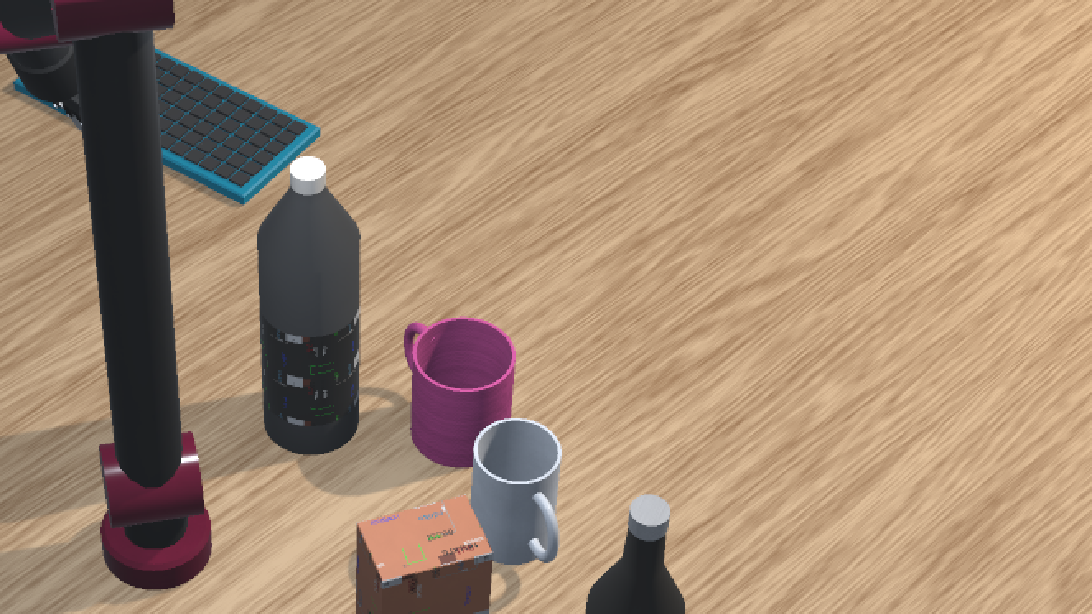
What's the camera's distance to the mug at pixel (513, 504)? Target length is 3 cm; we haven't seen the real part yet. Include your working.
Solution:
Physical size: about 12.8 cm
Edge pixels: (514, 564), (517, 419)
Size in pixels = sqrt((517 - 514)^2 + (564 - 419)^2) = 145 px
Focal length: about 2420 px
Distance from the camera = focal length * physical size / size in pixels = 2420 * 12.8 / 145 = 213.6 cm
